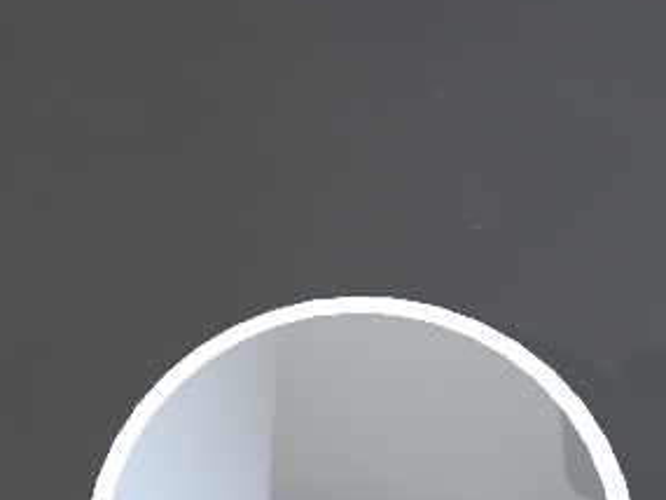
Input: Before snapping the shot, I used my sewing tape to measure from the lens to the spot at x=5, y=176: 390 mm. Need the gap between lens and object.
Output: It's 390 mm away.
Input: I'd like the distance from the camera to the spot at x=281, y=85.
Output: 404 mm.
